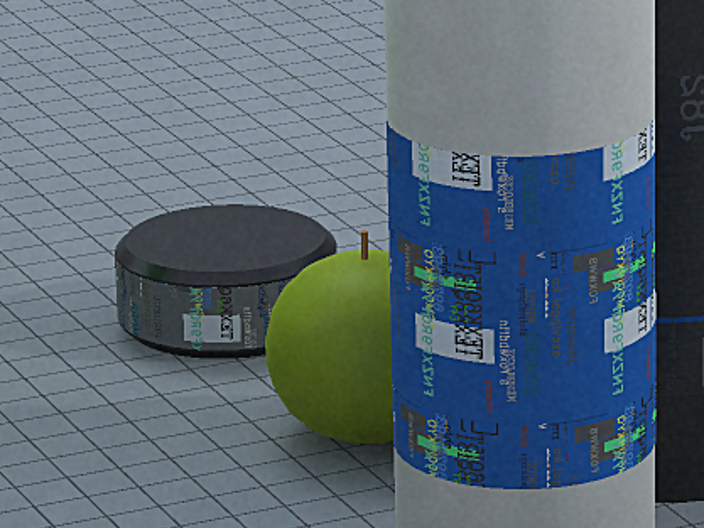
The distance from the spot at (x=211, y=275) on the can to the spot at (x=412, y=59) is 0.27 m.
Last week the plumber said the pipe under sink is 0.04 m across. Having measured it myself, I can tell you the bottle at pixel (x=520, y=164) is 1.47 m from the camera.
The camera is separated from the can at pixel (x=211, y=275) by 1.73 m.
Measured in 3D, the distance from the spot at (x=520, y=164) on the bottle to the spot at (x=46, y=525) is 0.23 m.
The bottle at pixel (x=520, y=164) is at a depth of 1.47 m.
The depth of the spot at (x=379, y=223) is 1.88 m.
